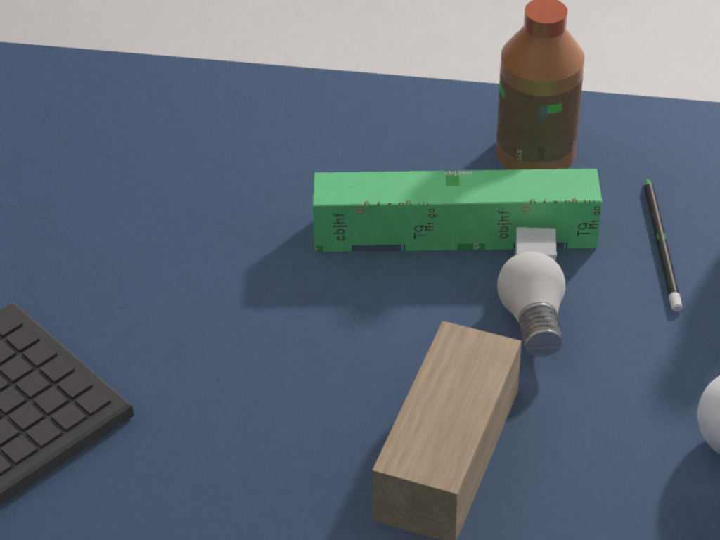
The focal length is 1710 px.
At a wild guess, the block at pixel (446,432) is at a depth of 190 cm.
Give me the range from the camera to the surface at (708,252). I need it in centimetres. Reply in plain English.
The surface at (708,252) sits 119.3 cm from the camera.
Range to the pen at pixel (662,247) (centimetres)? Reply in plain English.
The pen at pixel (662,247) is at a depth of 118.8 cm.
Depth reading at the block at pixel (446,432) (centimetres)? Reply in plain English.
The z-distance from the camera to the block at pixel (446,432) is 101.7 cm.
